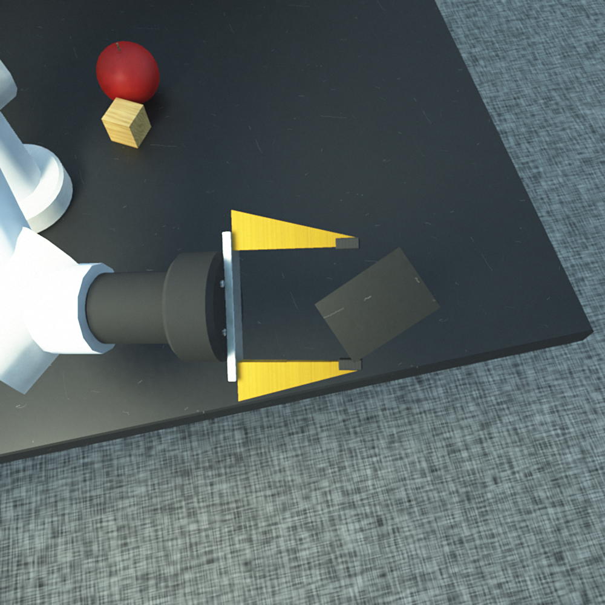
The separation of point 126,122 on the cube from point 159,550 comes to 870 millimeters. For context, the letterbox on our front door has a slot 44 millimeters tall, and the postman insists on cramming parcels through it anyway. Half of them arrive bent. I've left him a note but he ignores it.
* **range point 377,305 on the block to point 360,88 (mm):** 413
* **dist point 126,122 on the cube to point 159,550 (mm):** 870
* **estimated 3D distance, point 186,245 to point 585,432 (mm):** 1034
